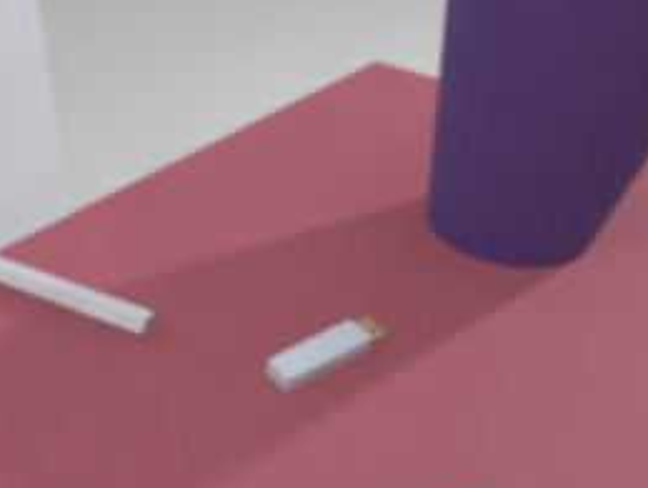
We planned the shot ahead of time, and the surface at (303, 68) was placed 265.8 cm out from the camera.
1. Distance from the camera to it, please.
265.8 cm.
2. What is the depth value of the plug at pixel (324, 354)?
The depth is 21.2 cm.
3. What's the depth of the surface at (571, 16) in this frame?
It's 21.4 cm away.
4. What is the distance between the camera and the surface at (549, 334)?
24.1 cm from the camera.
